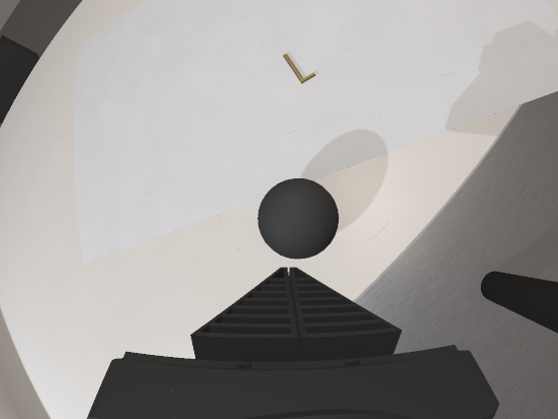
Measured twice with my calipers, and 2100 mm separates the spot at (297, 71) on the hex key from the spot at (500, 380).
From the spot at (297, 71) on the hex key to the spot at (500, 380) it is 2100 mm.
